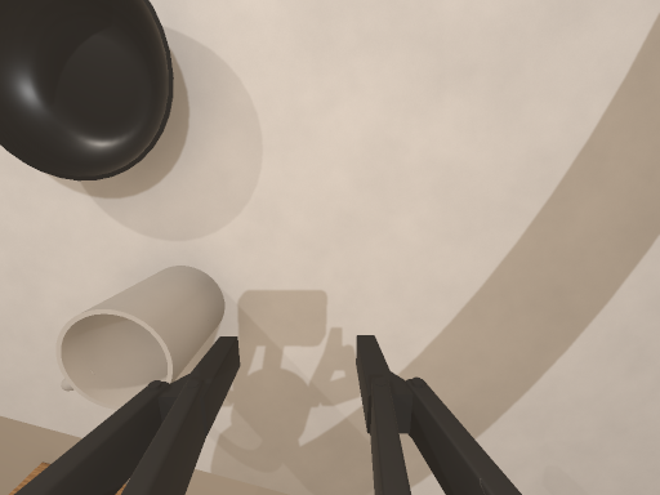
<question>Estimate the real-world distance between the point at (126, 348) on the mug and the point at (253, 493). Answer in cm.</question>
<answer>I get 142.6 centimeters.</answer>
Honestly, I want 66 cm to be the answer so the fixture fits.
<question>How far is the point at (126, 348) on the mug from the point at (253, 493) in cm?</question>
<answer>They're about 142.6 centimeters apart.</answer>
